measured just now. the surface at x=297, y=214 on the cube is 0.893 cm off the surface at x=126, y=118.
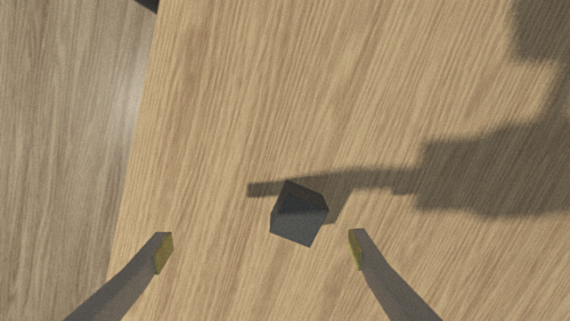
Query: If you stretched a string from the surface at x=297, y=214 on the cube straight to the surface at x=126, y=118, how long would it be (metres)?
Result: It looks closer to 0.893 m, so I'd double-check that 0.893 cm.
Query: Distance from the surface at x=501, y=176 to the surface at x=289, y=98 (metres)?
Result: about 0.169 m
